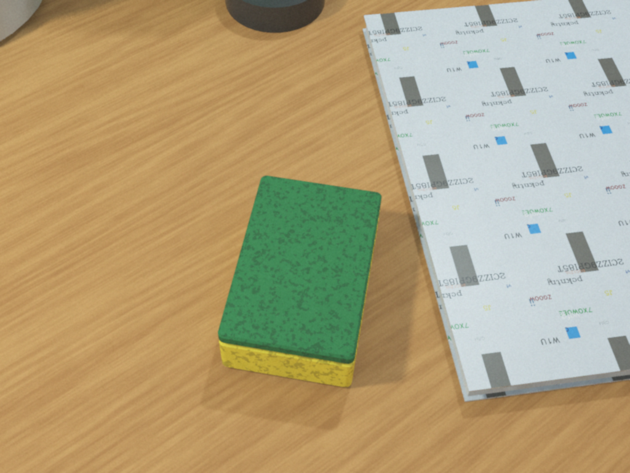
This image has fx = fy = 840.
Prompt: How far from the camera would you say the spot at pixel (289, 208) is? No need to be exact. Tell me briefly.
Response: The camera is 39 cm from the spot at pixel (289, 208).

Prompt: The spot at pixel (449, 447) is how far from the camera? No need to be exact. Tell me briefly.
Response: Approximately 36 cm.

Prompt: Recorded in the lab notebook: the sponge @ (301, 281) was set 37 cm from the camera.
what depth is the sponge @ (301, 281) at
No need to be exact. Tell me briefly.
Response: Using the given value, 37 cm.

